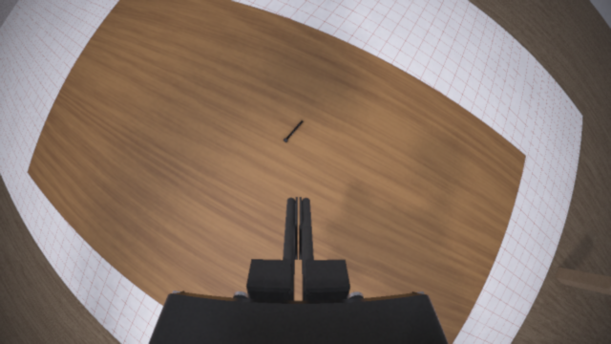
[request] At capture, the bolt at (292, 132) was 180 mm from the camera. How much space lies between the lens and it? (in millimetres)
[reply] 180 mm
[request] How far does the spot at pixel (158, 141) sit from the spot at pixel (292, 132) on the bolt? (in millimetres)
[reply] Around 107 mm
